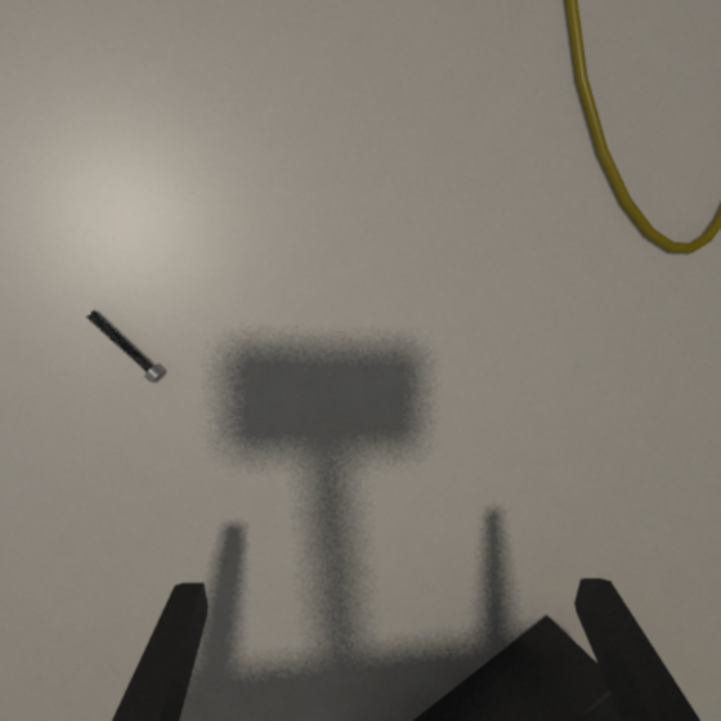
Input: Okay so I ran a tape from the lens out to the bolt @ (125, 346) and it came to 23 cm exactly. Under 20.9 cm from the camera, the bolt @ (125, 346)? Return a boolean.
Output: false
